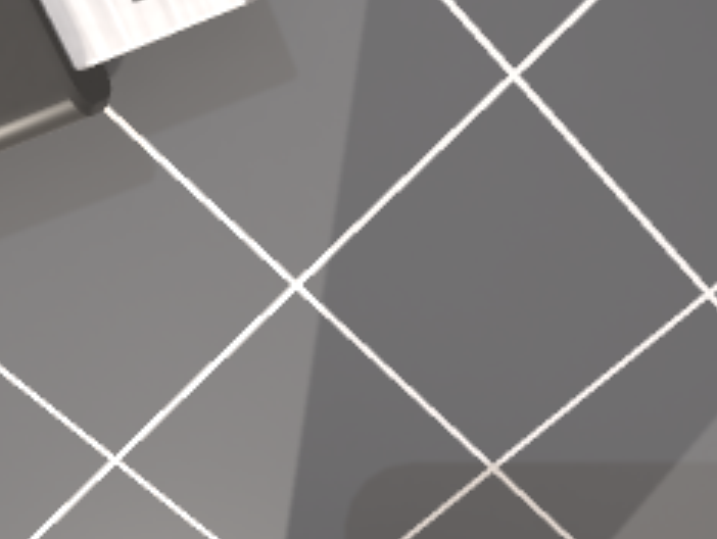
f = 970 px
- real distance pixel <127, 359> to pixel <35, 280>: 0.9 centimetres
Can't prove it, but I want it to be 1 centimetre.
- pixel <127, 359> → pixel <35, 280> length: 0.9 centimetres
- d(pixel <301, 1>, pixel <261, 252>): 1.8 centimetres
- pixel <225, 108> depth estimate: 7 centimetres
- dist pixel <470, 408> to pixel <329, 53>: 2.9 centimetres
